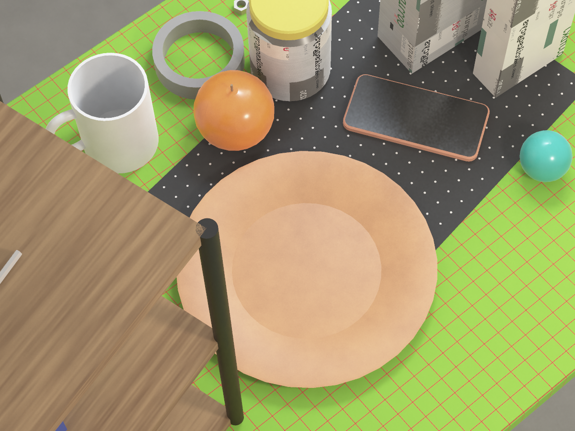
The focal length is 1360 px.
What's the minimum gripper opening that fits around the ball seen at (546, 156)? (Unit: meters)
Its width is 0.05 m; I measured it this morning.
0.05 m.
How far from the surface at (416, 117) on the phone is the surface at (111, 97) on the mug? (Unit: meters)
Approximately 0.31 m.
